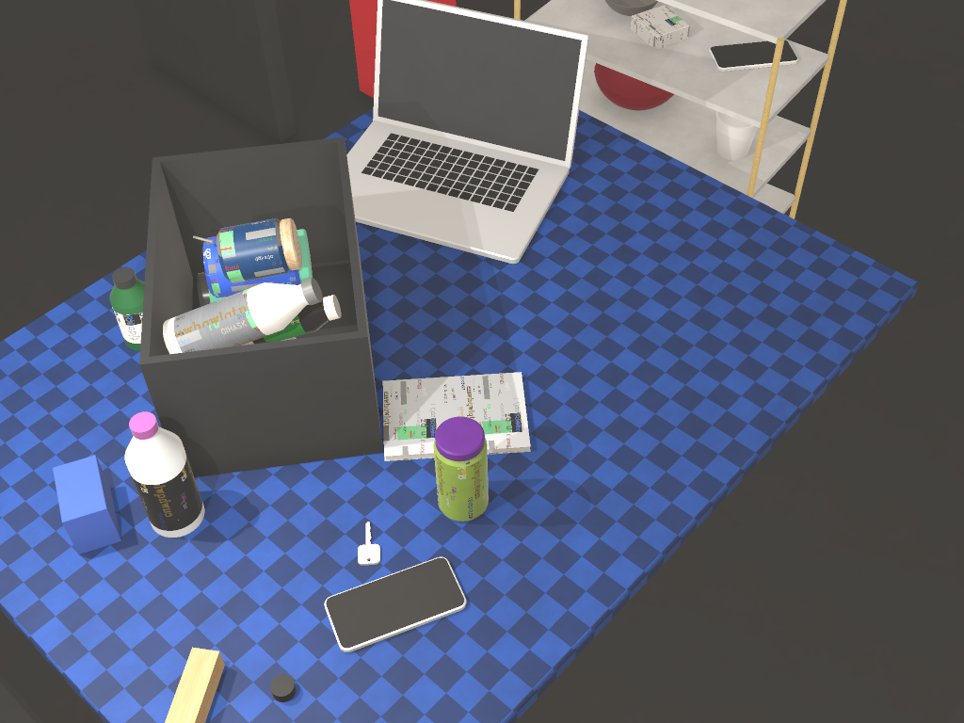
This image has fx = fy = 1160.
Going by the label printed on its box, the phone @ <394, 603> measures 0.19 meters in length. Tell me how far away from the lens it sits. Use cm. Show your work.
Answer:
Actual span ~ 19.0 cm (as stated)
Opposite edges: (332, 626), (457, 581)
Span in pixels = sqrt((457 - 332)**2 + (626 - 581)**2) = 133 px
Distance = focal length * actual span / span in pixels = 1160 * 19.0 / 133 = 165.7 cm
